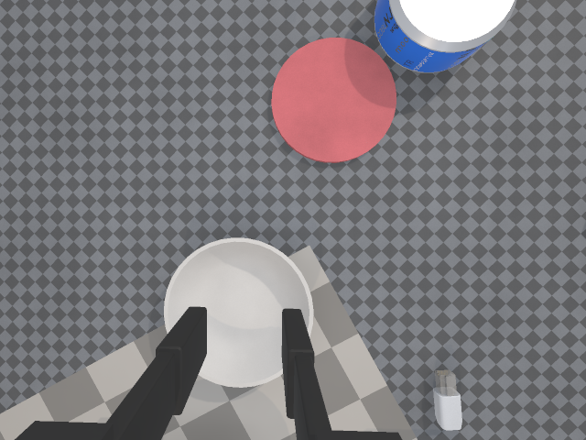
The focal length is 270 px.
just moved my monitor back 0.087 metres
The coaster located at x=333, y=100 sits 0.218 metres from the camera.
